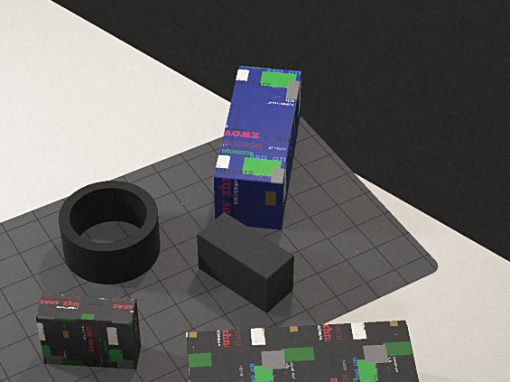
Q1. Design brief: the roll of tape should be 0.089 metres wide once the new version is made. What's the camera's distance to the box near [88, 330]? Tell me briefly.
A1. The depth of the box near [88, 330] is 1.106 metres.

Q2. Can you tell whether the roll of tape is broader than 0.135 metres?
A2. No

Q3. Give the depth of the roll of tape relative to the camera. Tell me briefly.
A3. The roll of tape sits 1.263 metres from the camera.

